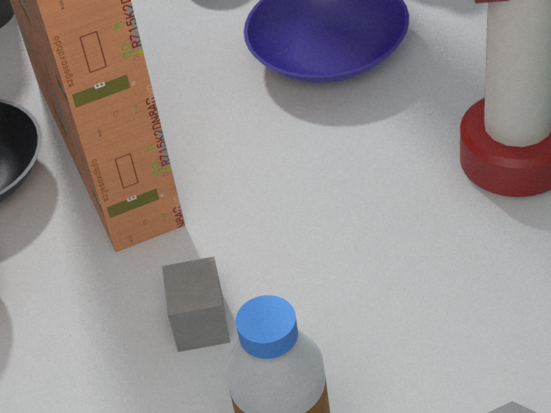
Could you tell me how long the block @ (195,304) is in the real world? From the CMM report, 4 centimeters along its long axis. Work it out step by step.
True size = 4.0 cm (given)
Answer: 4.0 cm
